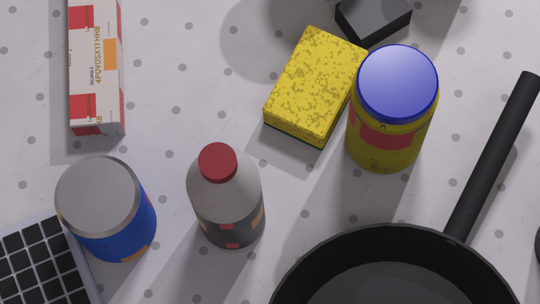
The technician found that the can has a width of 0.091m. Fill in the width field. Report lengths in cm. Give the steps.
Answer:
Actual size ≈ 9.1 cm (your figure)
So the width is 9.1 cm.
